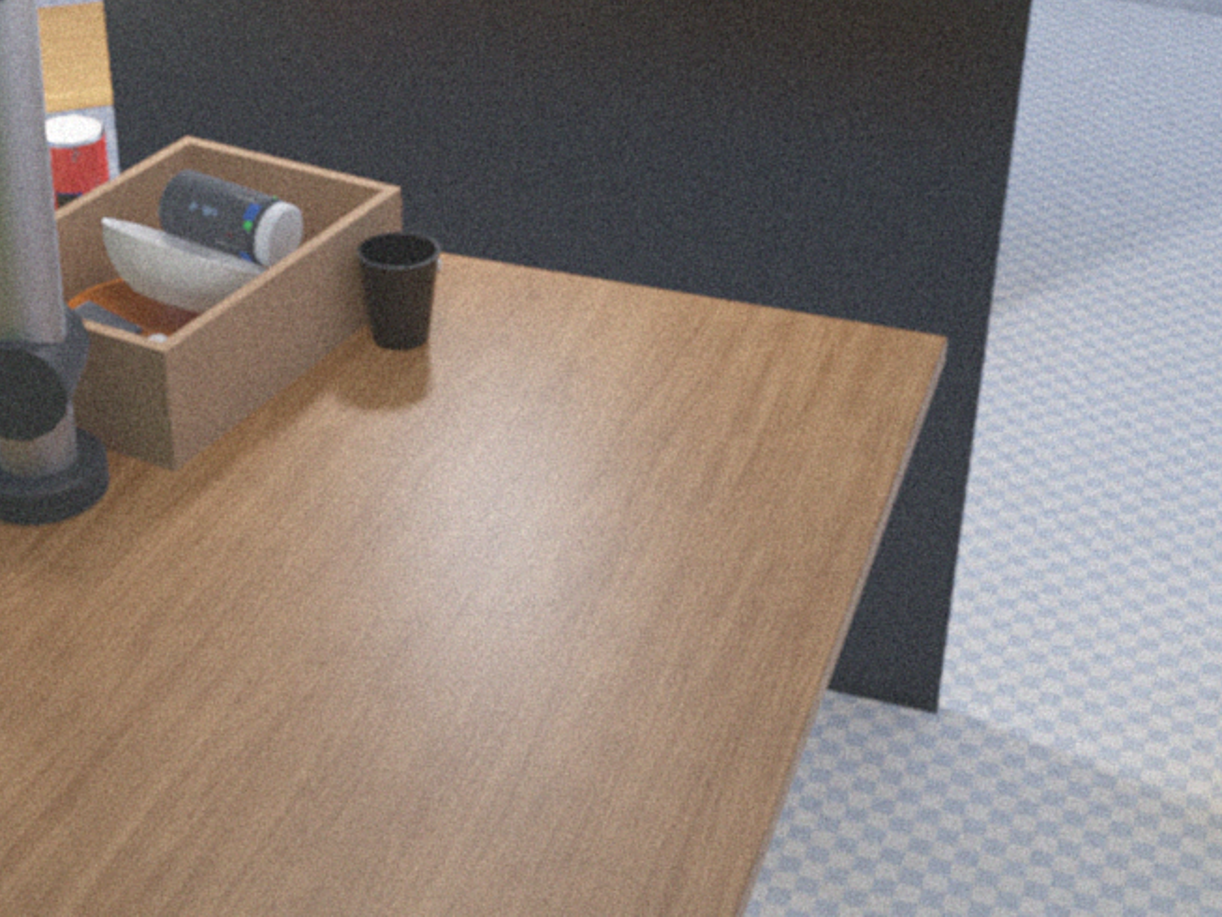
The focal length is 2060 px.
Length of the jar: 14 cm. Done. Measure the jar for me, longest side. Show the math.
Physical span = 14.0 cm (given)
No estimate is needed, so the answer is 14.0 cm.
